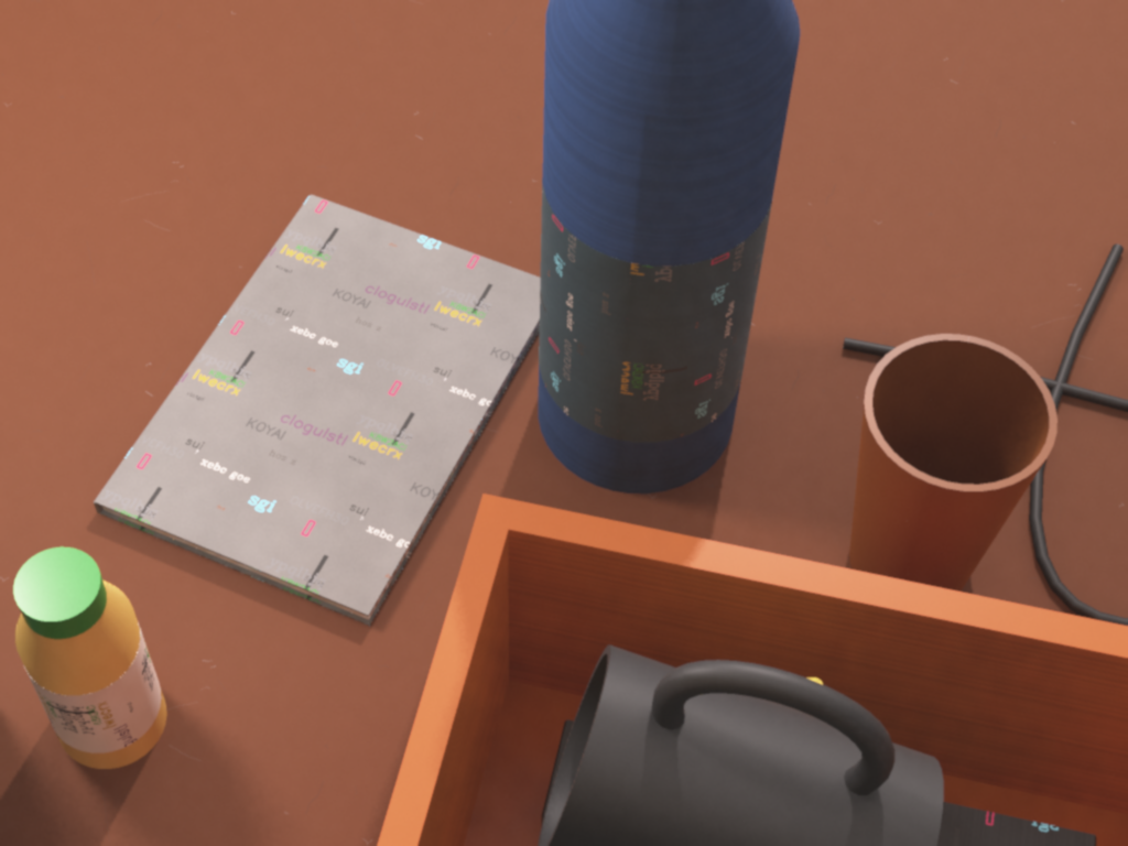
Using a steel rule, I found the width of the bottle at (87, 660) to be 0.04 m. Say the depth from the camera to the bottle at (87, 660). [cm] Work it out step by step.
Physical size = 4.0 cm, as given
Opposite edges: (32, 681), (140, 632)
Size in the image = √((140 − 32)² + (681 − 632)²) = 119 px
Focal length ≈ 1850 px
Distance = focal length × physical size ÷ size in the image = 1850 × 4.0 ÷ 119 = 62.2 cm
